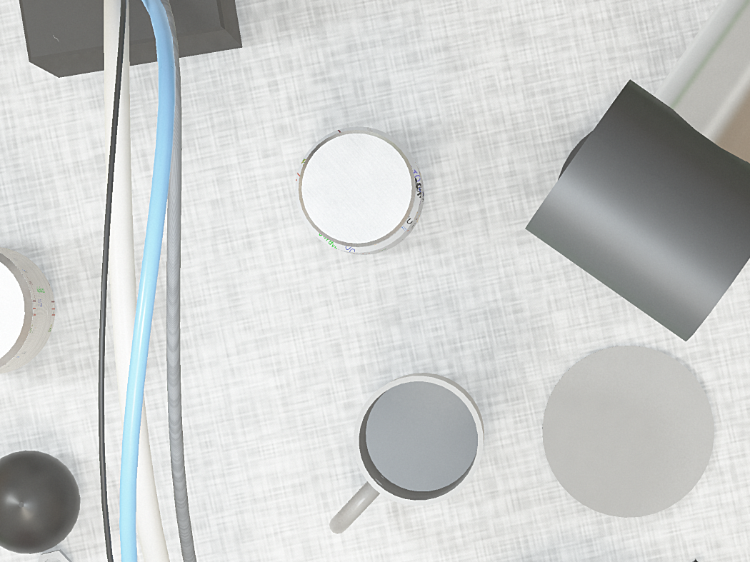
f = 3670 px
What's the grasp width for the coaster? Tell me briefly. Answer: Probably around 0.1 m.
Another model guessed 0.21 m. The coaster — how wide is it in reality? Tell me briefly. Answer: About 0.1 m.
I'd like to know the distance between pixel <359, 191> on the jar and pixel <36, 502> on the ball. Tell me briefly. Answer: Around 0.26 m, point to point.
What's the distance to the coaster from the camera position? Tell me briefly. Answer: Somewhere near 2.12 m.
